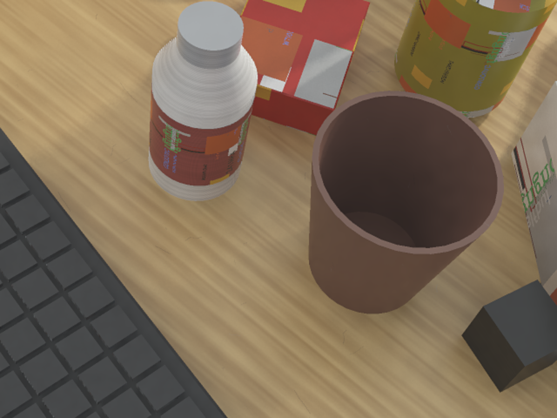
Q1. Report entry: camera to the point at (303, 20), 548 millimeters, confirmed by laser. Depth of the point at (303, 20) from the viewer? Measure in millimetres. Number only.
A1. 548

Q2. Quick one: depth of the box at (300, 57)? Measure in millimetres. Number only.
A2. 533

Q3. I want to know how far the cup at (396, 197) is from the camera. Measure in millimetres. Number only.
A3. 499

